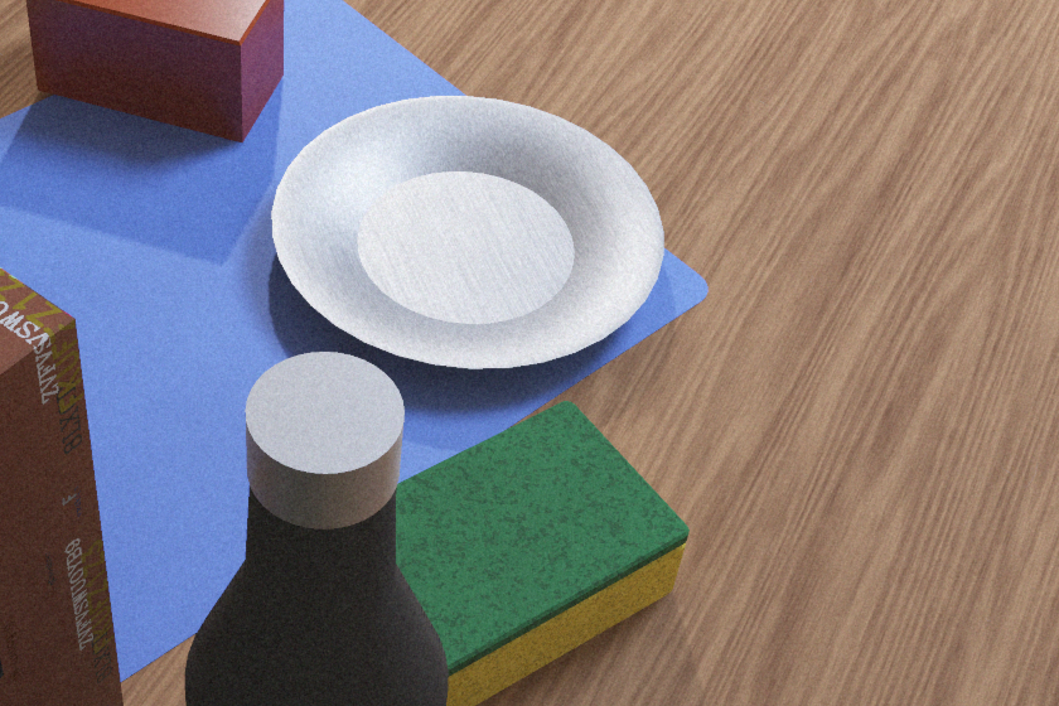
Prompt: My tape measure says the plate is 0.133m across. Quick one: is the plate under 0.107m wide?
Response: No.

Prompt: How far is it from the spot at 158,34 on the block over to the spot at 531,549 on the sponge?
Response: Around 0.241m.

